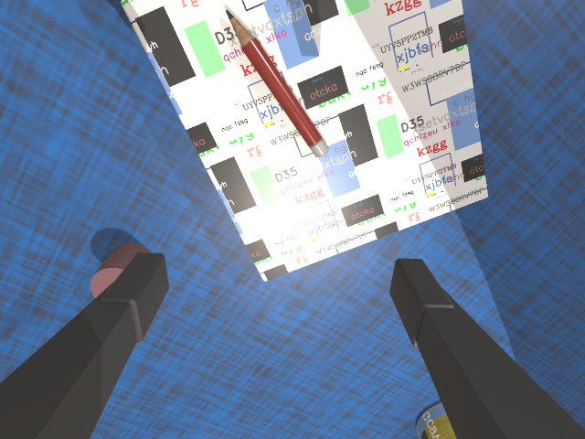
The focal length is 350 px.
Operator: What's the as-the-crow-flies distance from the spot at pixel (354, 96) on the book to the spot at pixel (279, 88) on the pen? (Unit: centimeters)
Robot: 4.4cm
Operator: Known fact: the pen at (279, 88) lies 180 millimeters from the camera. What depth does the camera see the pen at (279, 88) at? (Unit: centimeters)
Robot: 18cm
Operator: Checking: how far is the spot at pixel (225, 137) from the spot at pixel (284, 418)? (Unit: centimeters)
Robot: 28.5cm
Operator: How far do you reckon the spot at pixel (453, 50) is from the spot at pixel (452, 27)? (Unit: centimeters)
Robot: 1.1cm
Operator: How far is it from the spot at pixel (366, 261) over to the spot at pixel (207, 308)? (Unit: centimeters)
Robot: 13.4cm
